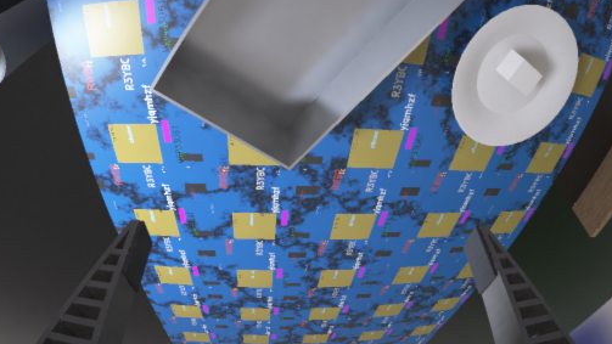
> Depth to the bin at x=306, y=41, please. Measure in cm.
I'd estimate 39.6 cm.
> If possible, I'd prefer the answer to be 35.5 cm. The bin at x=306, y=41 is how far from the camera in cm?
Its depth is about 39.6 cm.
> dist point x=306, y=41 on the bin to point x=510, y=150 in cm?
Somewhere around 39.4 cm.
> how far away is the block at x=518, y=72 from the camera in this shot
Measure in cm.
I'd estimate 39.9 cm.
